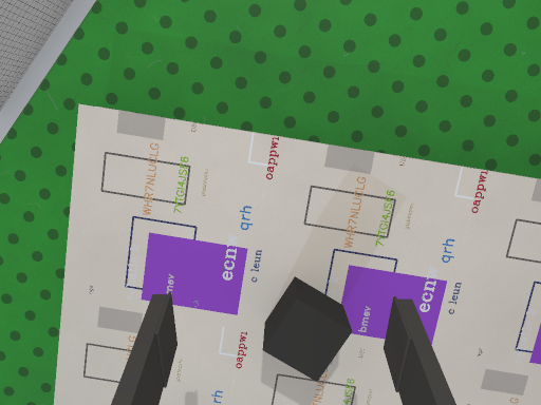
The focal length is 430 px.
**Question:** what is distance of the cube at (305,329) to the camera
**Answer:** about 15.8 cm

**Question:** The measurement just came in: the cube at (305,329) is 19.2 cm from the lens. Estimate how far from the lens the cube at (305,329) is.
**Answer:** 19.2 cm

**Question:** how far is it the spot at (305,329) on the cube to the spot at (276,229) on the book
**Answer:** about 5.1 cm

